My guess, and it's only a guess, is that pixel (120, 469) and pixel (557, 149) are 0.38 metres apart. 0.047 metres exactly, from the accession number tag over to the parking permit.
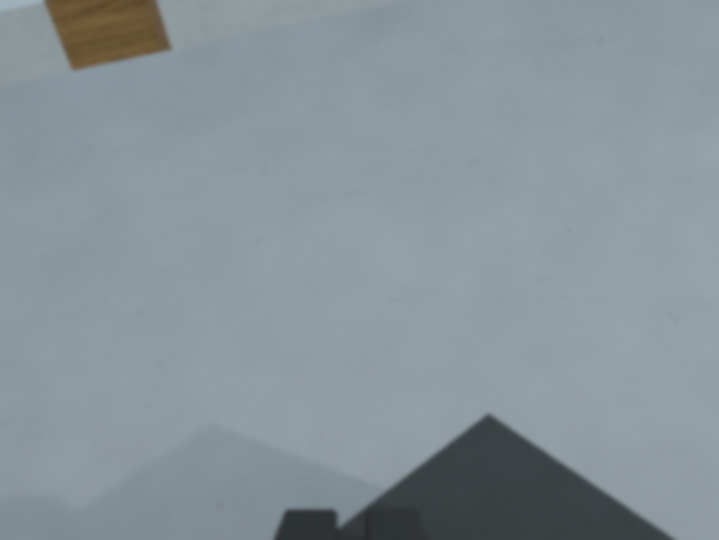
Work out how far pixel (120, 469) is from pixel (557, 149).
About 0.219 metres

